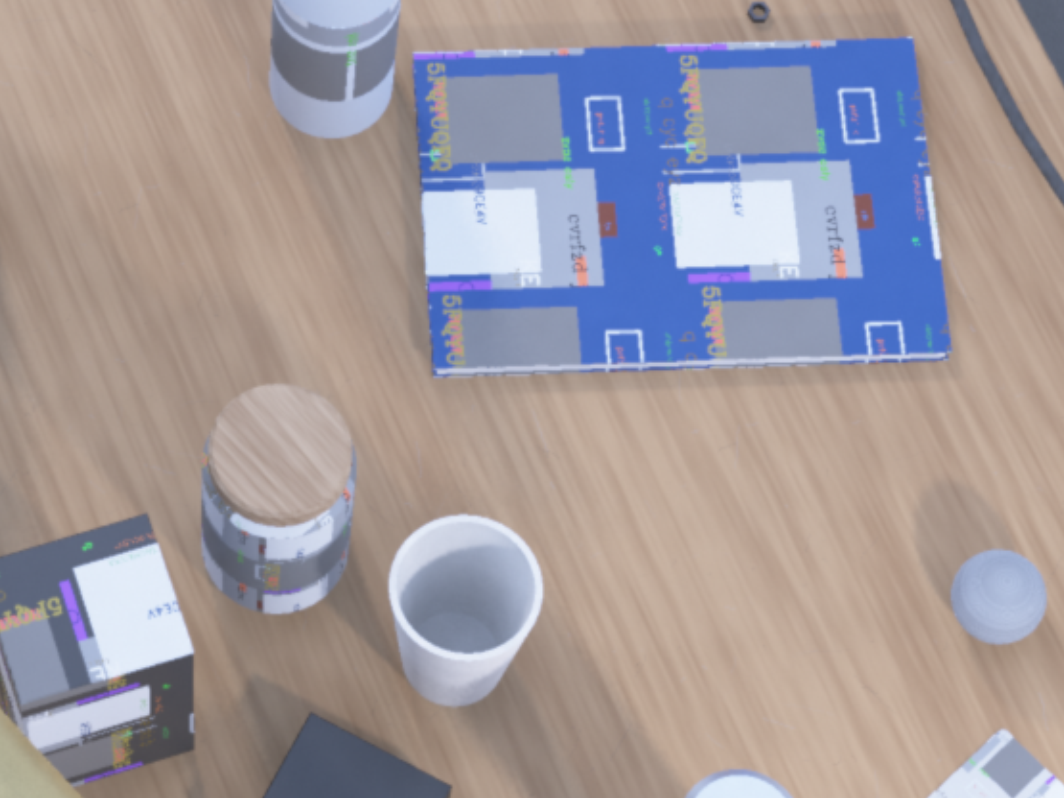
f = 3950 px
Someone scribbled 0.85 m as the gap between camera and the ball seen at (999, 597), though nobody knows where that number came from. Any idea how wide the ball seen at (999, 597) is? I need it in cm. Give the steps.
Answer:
Distance ≈ 178.1 cm
Opposite edges: (965, 563), (1033, 630)
Size in pixels = sqrt((1033 - 965)^2 + (630 - 563)^2) = 95 px
Real size = distance * size in pixels / focal length = 178.1 * 95 / 3950 = 4.3 cm
